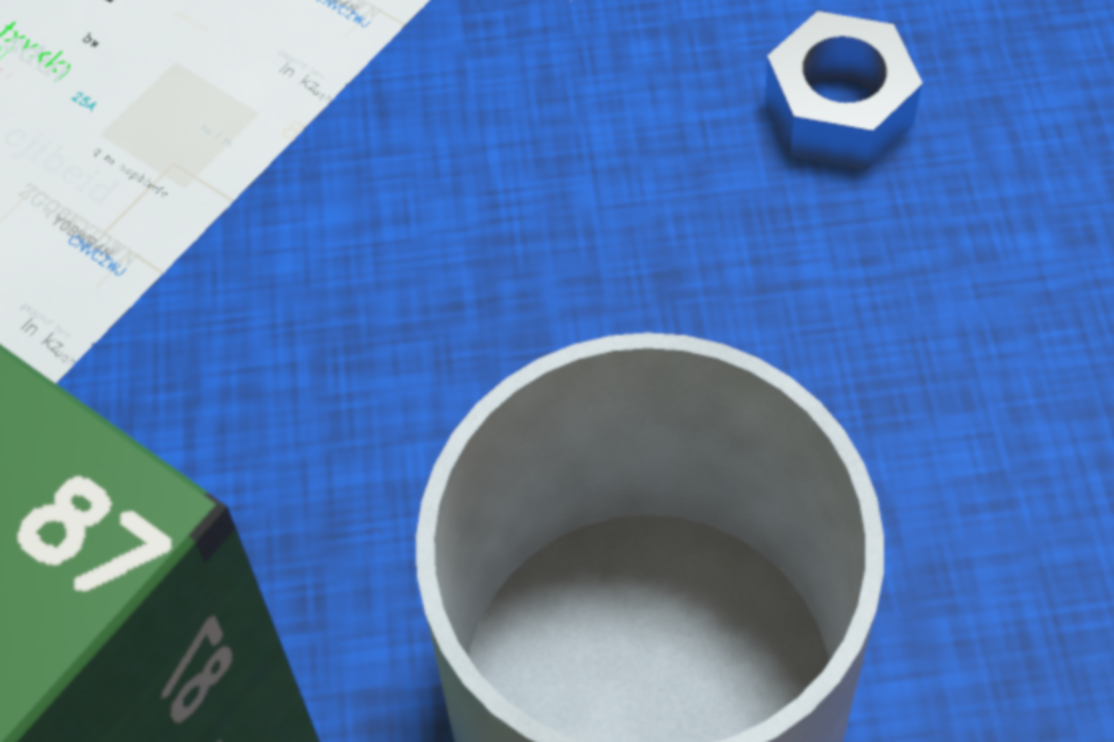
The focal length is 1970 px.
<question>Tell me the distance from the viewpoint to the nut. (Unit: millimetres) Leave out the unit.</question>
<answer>482</answer>
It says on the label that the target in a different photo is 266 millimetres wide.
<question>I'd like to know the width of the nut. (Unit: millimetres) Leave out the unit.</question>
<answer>36</answer>
